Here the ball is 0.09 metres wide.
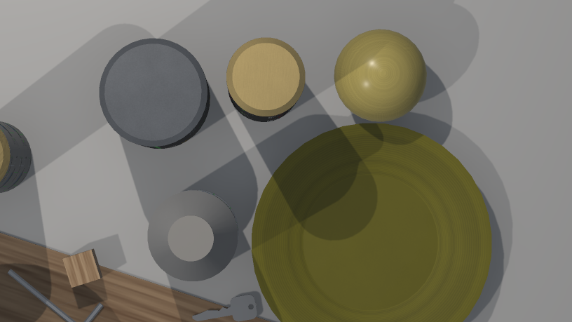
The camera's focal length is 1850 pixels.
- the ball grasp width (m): 0.09
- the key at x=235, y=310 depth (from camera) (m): 1.88
